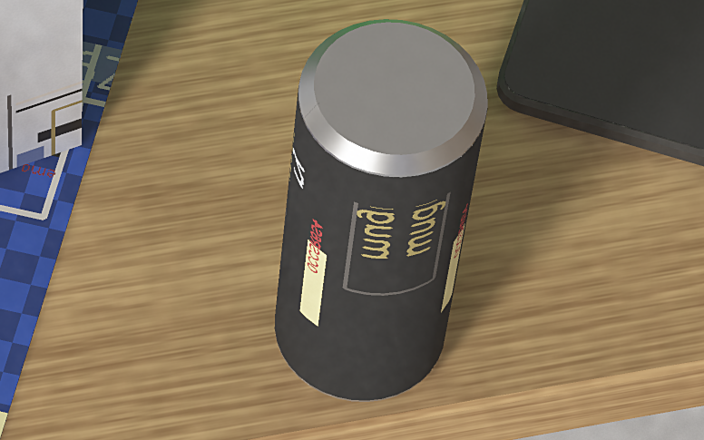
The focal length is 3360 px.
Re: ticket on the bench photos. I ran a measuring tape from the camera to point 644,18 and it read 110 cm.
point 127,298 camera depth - 103.8 cm
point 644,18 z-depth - 110 cm
